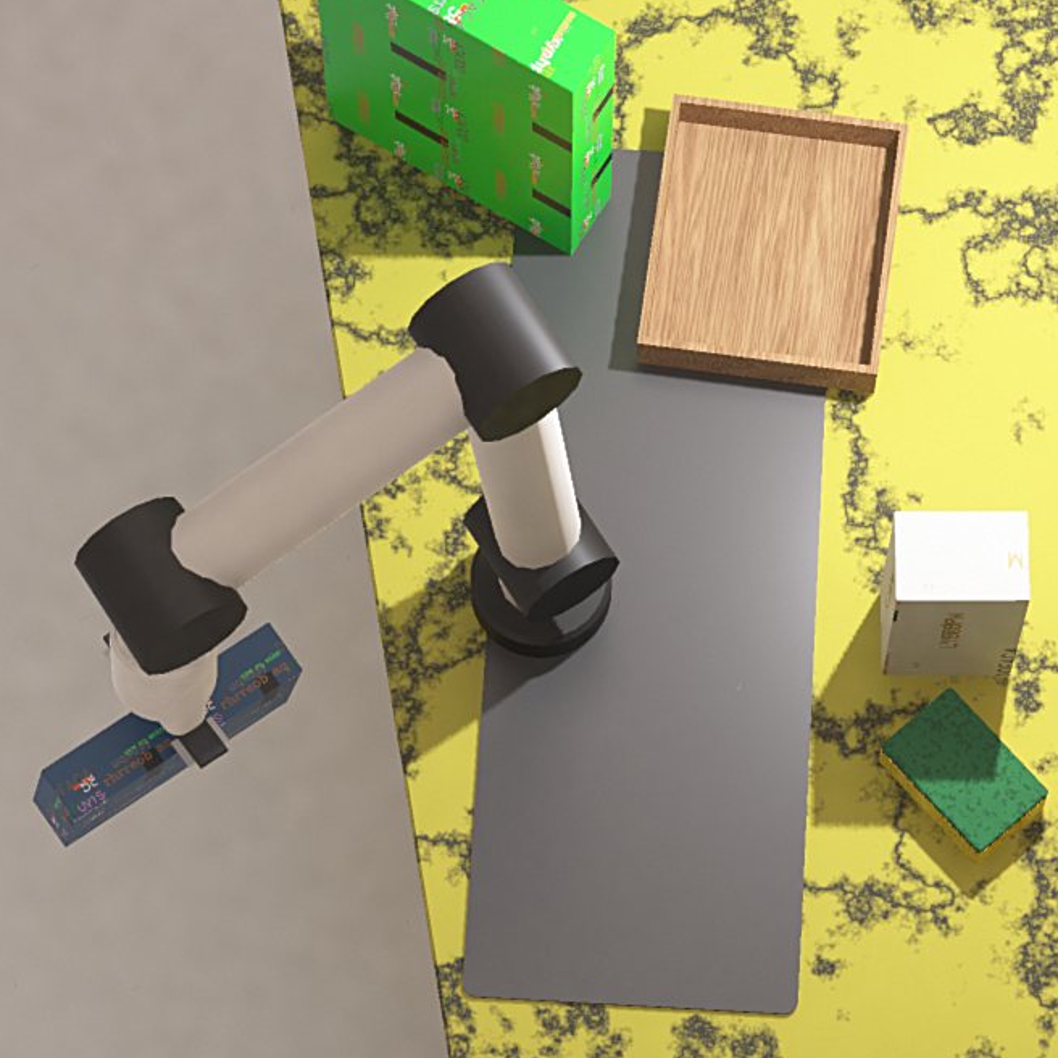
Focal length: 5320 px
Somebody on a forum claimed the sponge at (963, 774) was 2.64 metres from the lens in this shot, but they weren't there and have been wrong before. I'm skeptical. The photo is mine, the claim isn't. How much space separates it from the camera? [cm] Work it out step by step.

Physical size ≈ 10.5 cm
Edges: (911, 719), (1015, 831)
Apparent size = √((1015 − 911)² + (831 − 719)²) = 153 px
Distance from the camera = focal length × physical size ÷ apparent size = 5320 × 10.5 ÷ 153 = 365.1 cm
